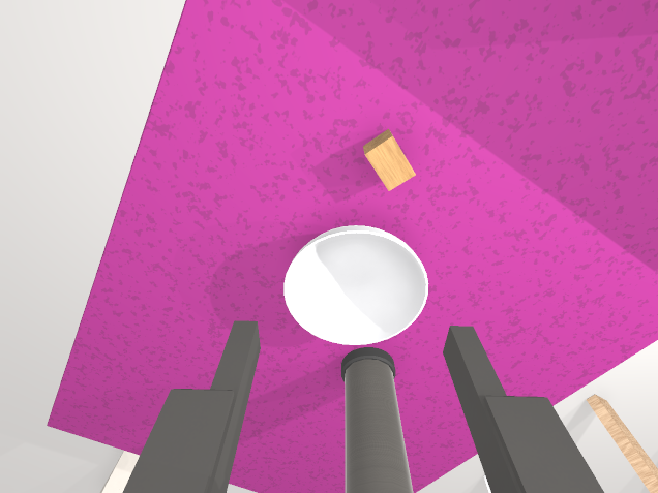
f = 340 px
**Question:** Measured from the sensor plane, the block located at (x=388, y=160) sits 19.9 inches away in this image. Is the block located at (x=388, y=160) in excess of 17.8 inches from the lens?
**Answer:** Yes.

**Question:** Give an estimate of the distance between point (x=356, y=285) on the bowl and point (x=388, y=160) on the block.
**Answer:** 10.5 inches.

